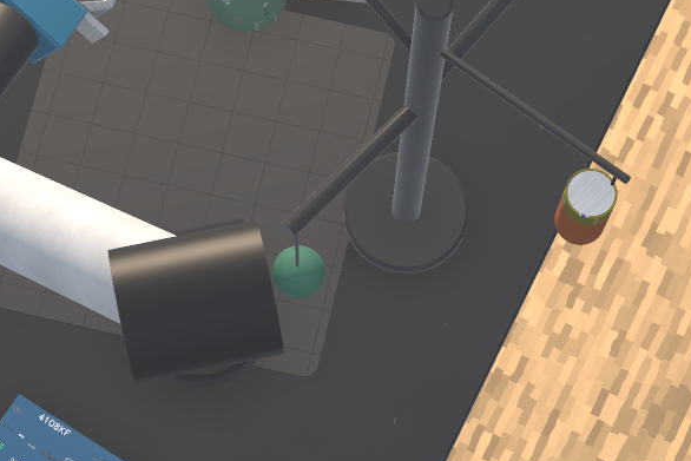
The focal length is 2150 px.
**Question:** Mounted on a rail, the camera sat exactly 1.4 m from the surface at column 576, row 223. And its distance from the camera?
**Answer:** 1.4 m

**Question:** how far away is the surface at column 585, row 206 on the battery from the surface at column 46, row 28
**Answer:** Roughly 0.49 m

